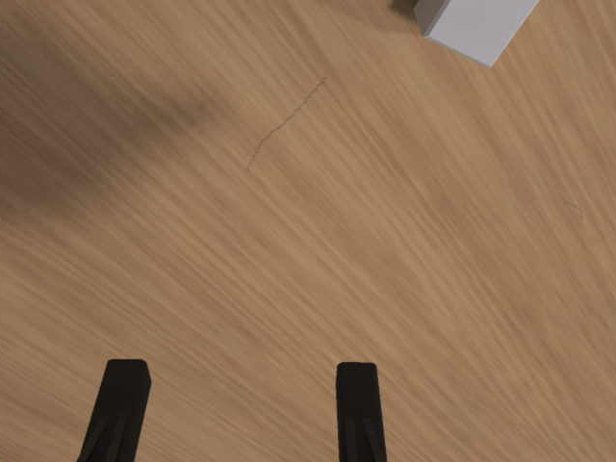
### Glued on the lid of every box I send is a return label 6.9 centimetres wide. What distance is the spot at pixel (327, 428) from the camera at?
32.4 centimetres

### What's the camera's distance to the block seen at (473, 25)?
15.8 centimetres

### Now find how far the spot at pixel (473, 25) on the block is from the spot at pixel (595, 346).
18.4 centimetres

